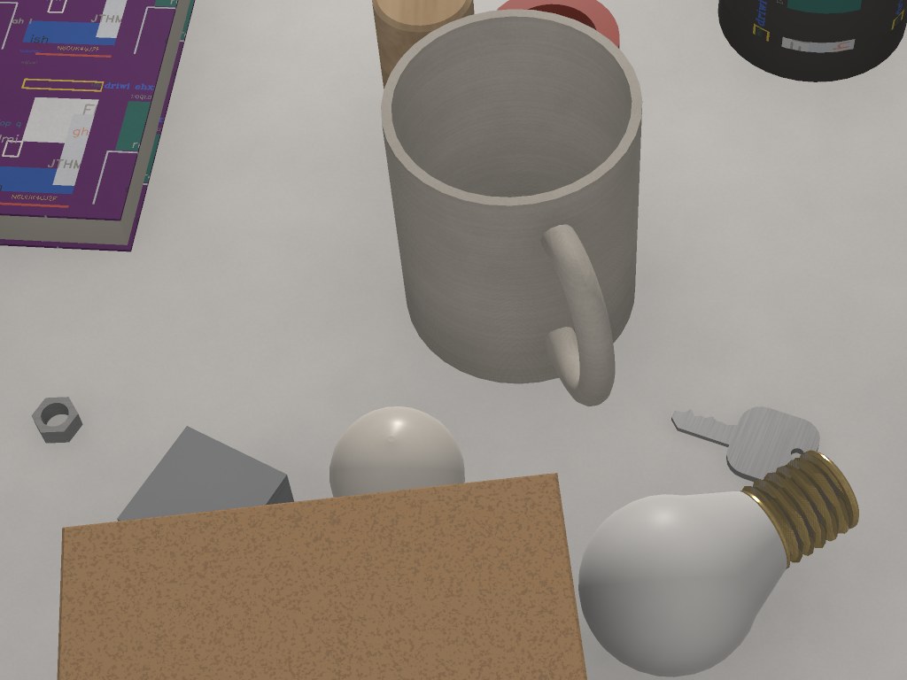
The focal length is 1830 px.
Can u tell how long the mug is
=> Around 0.116 meters.
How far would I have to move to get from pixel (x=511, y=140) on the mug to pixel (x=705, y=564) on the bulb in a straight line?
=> Around 0.17 meters.
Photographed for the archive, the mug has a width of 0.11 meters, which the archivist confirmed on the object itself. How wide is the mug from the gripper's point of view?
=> 0.11 meters.
